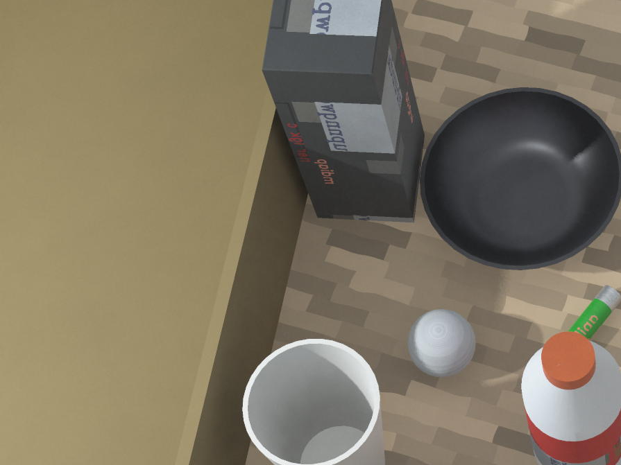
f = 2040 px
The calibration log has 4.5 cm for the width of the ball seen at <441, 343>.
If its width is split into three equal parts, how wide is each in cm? It works out to 1.5 cm.
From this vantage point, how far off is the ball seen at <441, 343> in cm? 135.7 cm.
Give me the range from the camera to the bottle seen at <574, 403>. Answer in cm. It's 123.7 cm away.
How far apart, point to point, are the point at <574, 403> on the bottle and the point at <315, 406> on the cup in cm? It comes to 20.1 cm.
